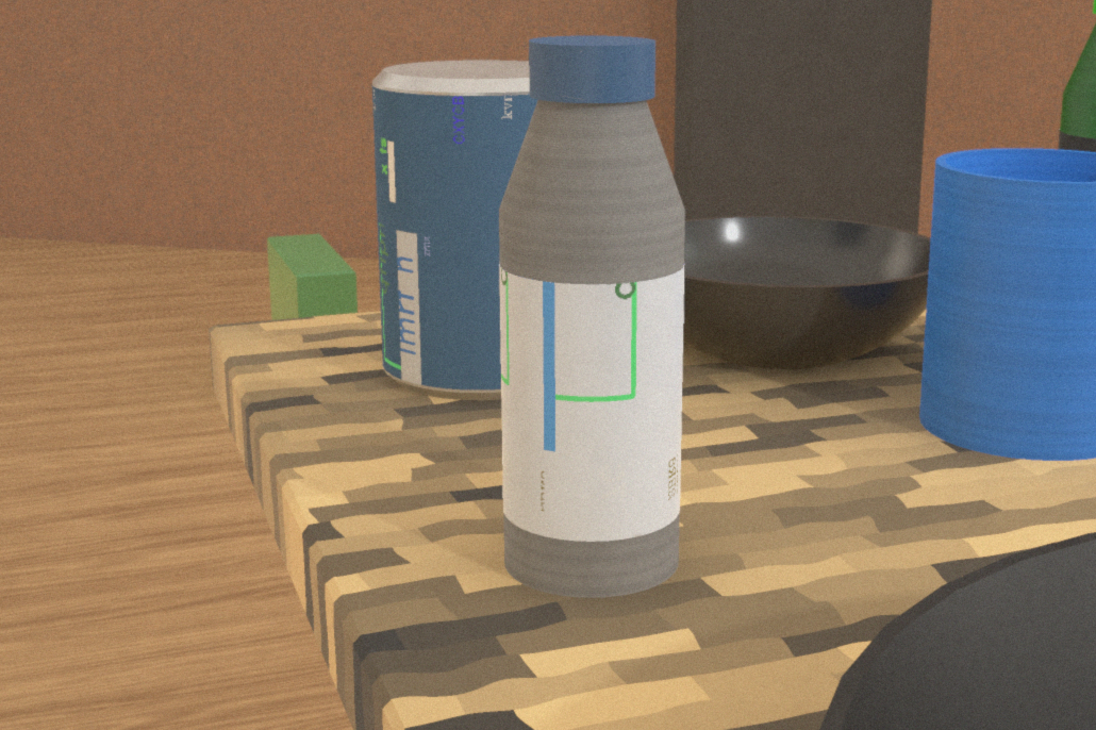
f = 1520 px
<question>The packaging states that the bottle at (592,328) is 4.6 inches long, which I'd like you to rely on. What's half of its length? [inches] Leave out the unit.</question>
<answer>2.3</answer>
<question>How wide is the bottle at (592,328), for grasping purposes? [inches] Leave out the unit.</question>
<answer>1.5</answer>
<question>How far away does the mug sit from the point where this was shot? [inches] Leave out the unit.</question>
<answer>15.6</answer>
